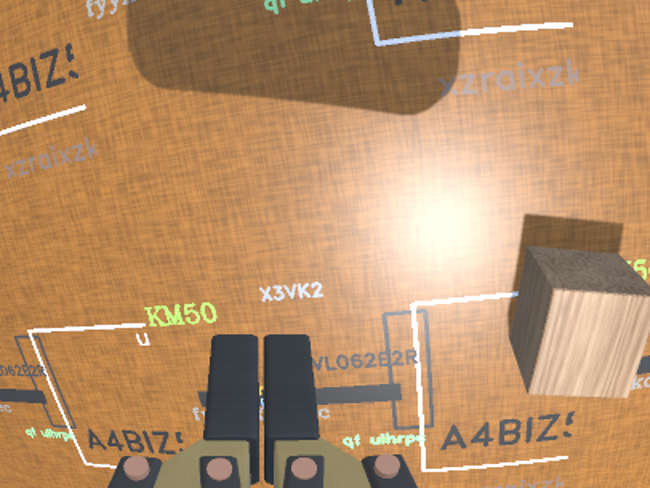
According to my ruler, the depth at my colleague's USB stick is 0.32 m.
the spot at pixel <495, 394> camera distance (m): 0.32
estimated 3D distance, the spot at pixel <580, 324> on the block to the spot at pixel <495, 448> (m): 0.14
